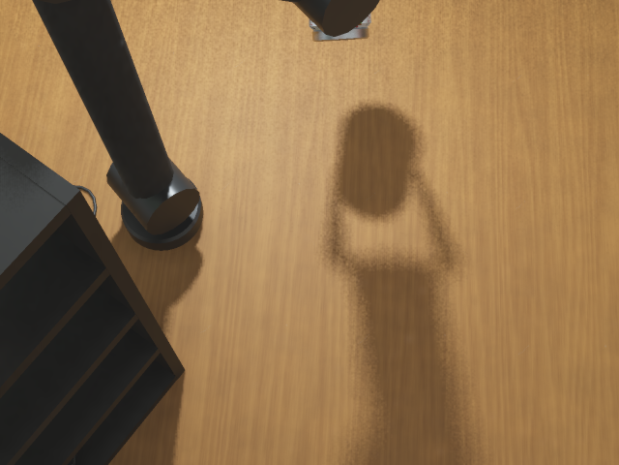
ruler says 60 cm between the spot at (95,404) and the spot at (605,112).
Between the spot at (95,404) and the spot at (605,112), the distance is 60 cm.
